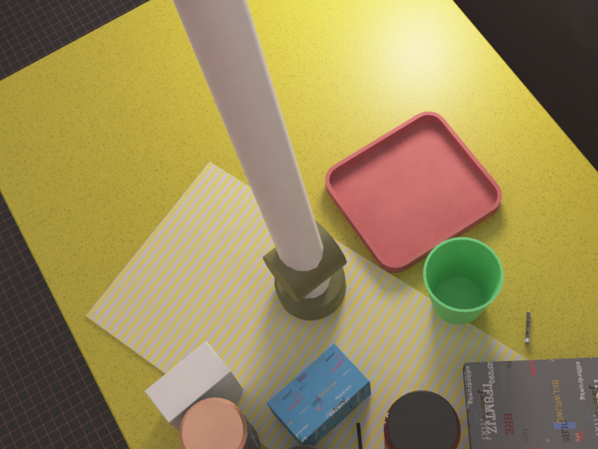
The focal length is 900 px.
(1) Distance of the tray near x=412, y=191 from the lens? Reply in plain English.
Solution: The tray near x=412, y=191 has a depth from the camera of 117.1 cm.
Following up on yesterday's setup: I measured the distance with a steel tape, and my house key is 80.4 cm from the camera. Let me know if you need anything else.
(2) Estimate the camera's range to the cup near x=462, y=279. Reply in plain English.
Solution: In camera coordinates, the cup near x=462, y=279 has a depth of 111.5 cm.
